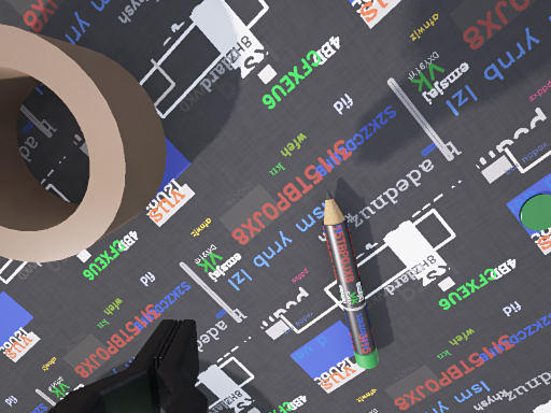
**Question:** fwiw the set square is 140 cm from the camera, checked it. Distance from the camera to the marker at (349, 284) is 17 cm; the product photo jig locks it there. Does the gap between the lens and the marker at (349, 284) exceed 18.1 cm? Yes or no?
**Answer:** no

